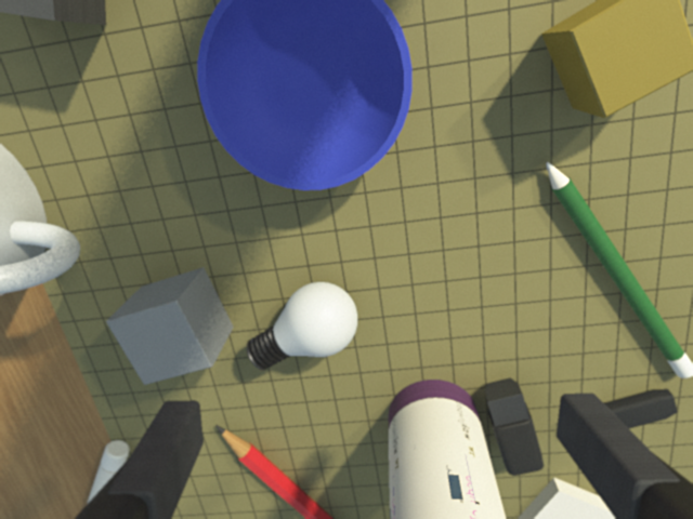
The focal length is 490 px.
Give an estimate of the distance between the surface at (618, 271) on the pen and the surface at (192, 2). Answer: 21 centimeters
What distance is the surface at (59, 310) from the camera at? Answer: 25.2 centimeters
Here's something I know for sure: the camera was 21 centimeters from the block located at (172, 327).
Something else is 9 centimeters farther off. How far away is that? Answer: 30 centimeters
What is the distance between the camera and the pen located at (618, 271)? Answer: 21.5 centimeters
